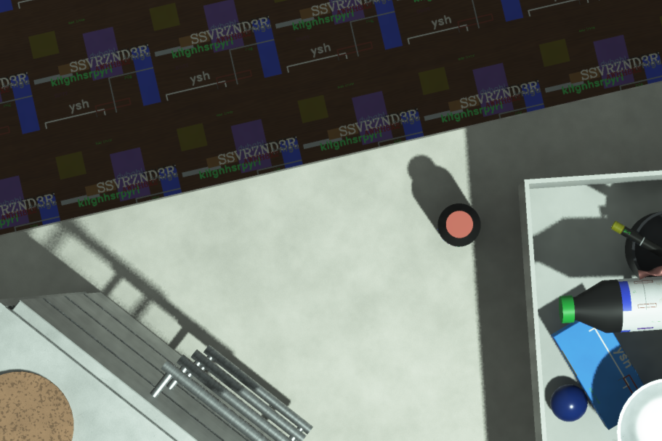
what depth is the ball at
282 centimetres
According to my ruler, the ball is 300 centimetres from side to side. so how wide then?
Roughly 4 centimetres. The 300 centimetres figure must have the wrong number or unit.
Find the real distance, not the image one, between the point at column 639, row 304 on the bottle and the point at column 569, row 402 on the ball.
19 centimetres
